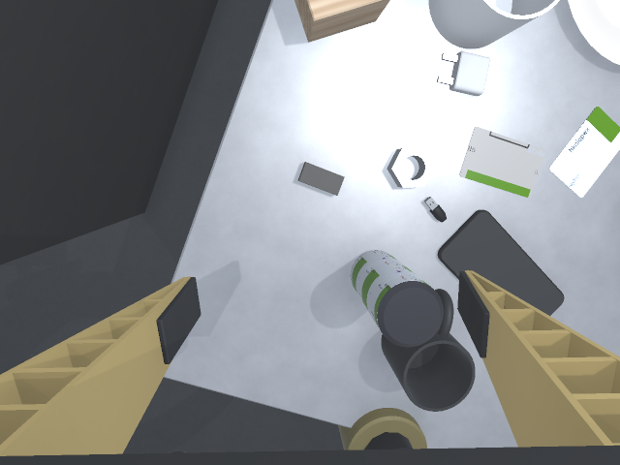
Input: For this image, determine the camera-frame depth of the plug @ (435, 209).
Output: 0.448 metres
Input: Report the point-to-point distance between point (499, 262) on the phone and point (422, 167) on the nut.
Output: 0.136 metres
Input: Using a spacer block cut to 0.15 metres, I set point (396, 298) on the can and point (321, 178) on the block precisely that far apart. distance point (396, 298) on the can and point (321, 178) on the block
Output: 0.15 metres
